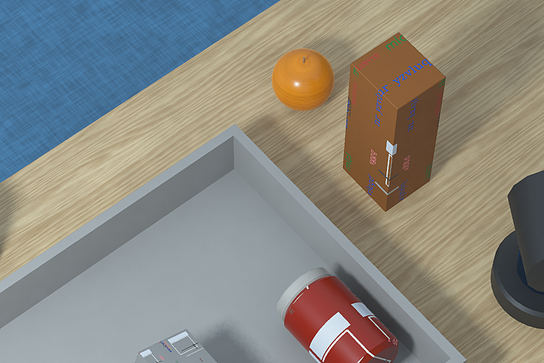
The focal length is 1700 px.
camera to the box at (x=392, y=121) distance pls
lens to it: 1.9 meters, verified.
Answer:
1.9 meters
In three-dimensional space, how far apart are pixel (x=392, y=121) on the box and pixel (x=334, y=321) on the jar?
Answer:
0.23 meters
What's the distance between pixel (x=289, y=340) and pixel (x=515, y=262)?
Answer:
0.28 meters
